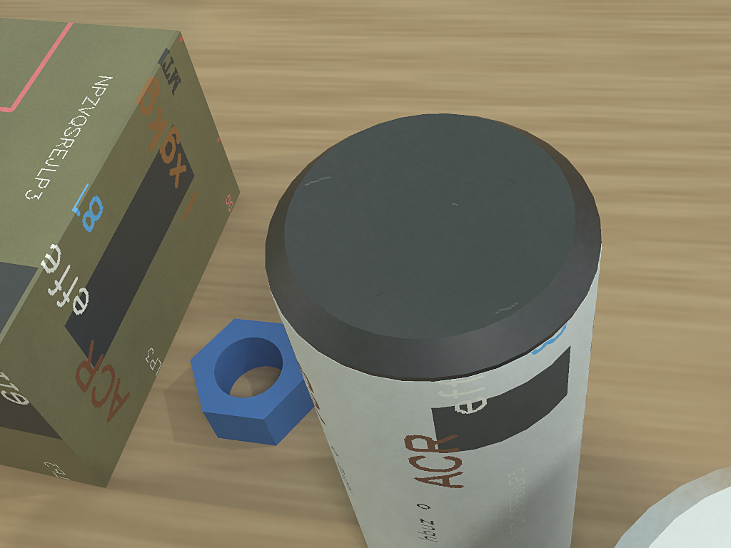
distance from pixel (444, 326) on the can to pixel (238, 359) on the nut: 16.2 cm
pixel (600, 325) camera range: 28.3 cm
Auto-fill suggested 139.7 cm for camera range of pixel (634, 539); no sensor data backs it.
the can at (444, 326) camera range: 13 cm
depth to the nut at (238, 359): 28.4 cm
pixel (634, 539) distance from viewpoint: 12.3 cm
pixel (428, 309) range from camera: 13.3 cm
